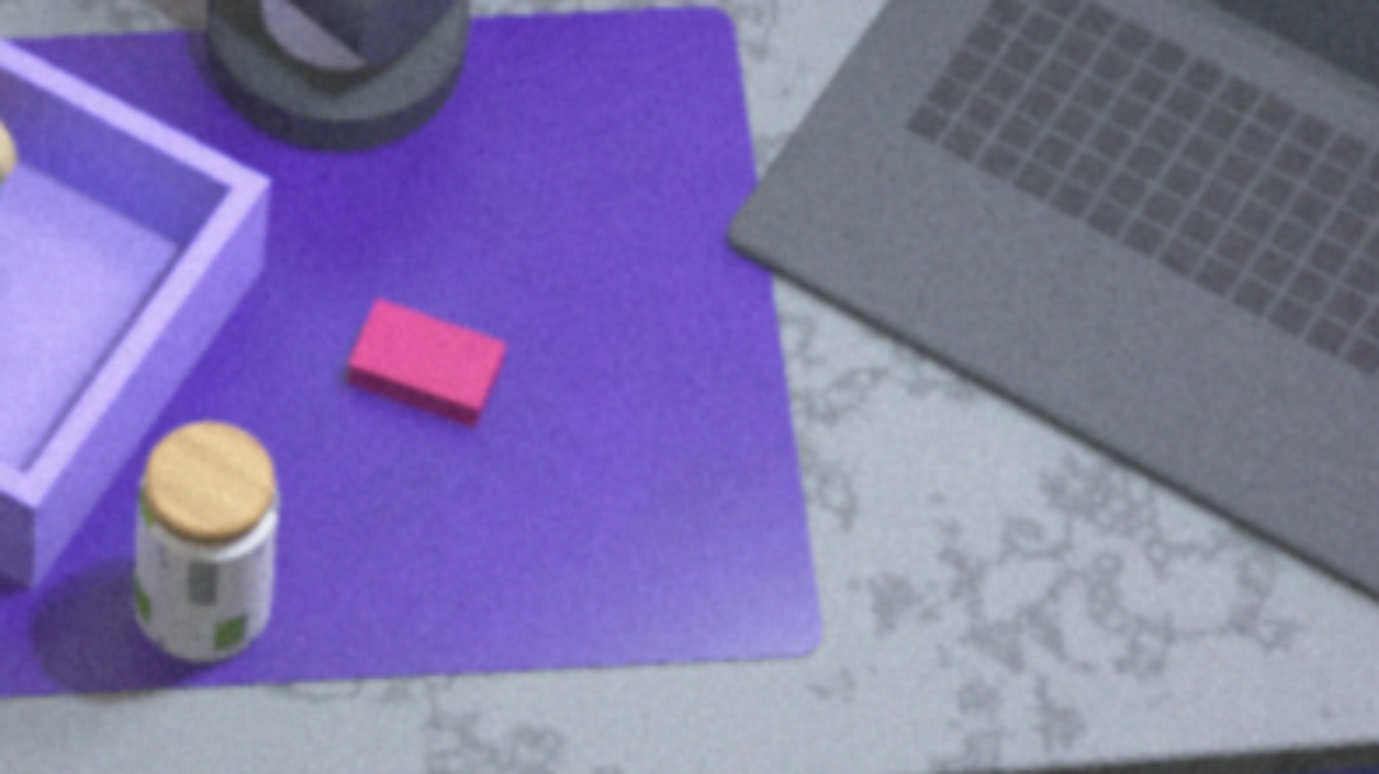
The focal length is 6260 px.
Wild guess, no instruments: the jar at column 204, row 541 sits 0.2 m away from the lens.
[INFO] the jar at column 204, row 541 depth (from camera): 2.69 m
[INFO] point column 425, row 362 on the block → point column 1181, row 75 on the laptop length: 0.4 m
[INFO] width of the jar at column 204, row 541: 0.06 m
